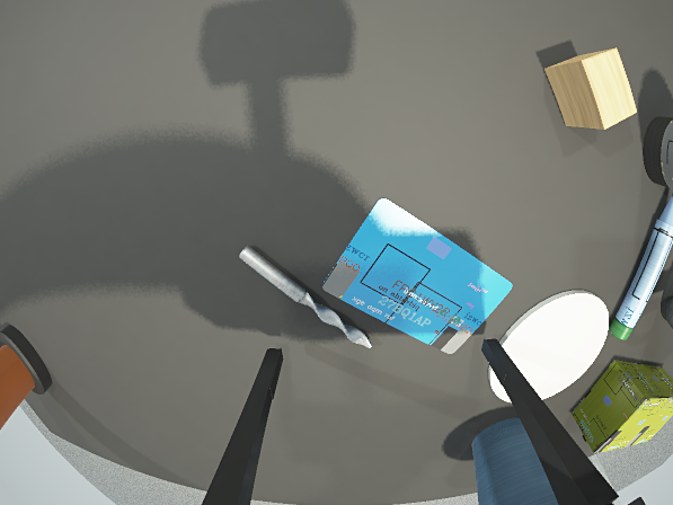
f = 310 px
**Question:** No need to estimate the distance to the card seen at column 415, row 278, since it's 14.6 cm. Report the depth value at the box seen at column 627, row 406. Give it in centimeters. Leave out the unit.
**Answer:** 13.4

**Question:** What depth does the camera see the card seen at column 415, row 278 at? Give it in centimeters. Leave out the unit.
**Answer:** 14.6

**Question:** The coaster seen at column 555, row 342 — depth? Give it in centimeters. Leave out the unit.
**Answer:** 15.4

